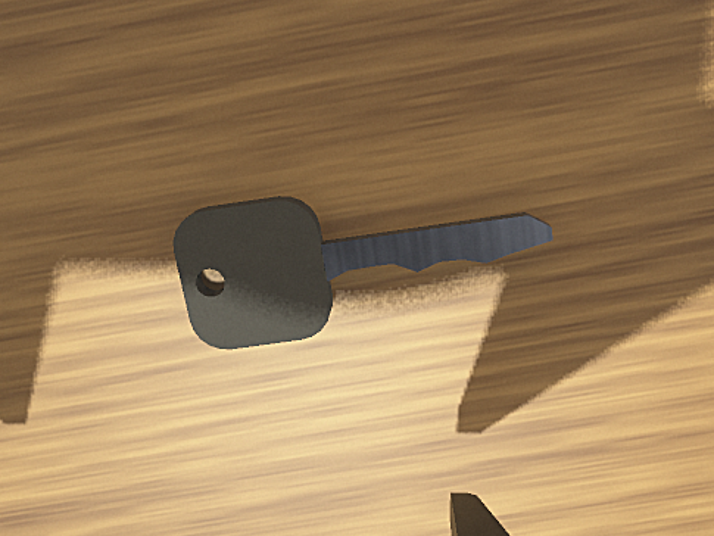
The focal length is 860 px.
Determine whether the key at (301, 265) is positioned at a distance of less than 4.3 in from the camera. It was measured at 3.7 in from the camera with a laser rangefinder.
Yes

